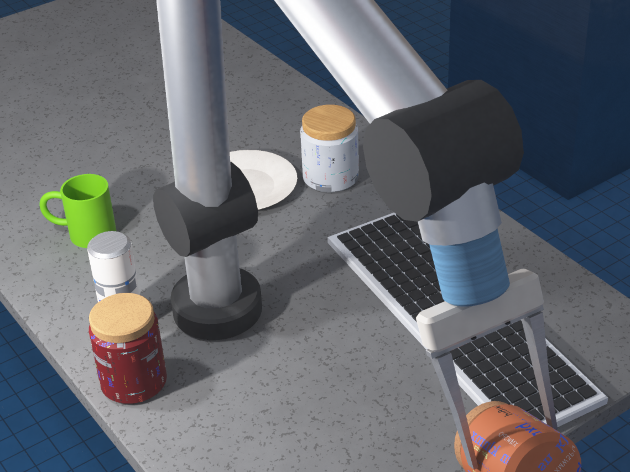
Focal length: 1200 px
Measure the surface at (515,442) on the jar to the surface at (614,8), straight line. Approximately 1.999 meters.
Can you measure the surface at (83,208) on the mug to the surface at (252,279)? Approximately 0.263 meters.
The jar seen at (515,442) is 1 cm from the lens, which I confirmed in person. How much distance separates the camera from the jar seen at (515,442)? I think there's been a mix-up: it looks like 1.012 meters, not 1 cm.
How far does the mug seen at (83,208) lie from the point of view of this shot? Approximately 1.625 meters.
